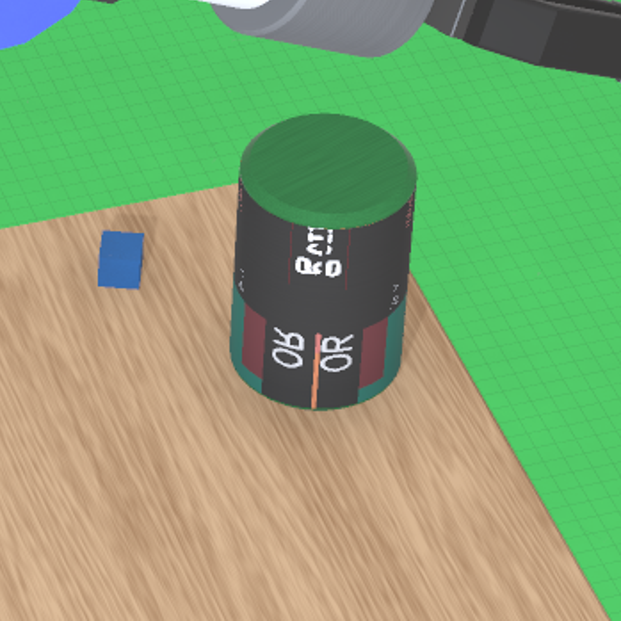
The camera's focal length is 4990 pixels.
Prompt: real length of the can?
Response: 0.13 m.

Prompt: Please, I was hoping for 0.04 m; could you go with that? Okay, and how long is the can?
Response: 0.13 m.

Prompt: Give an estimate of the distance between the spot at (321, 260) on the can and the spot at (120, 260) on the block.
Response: 0.14 m.

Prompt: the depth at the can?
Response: 2.07 m.

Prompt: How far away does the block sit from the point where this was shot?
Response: 2.18 m.

